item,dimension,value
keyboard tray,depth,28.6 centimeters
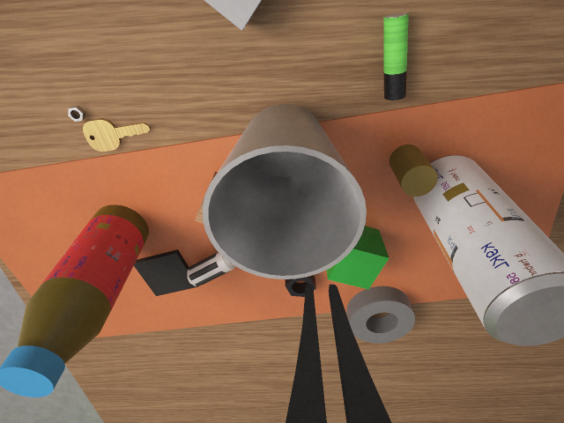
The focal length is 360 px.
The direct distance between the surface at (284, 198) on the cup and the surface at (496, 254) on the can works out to 13.7 centimeters.
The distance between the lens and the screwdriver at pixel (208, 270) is 31.8 centimeters.
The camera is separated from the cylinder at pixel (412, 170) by 24.4 centimeters.
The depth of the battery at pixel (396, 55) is 22.4 centimeters.
